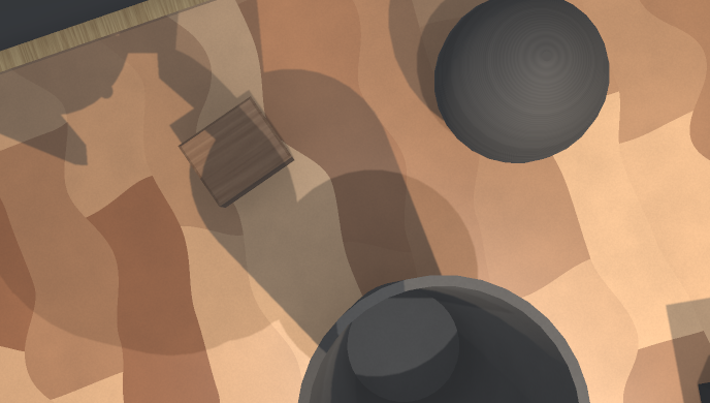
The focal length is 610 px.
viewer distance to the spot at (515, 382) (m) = 0.21
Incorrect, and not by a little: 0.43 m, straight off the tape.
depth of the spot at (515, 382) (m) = 0.43
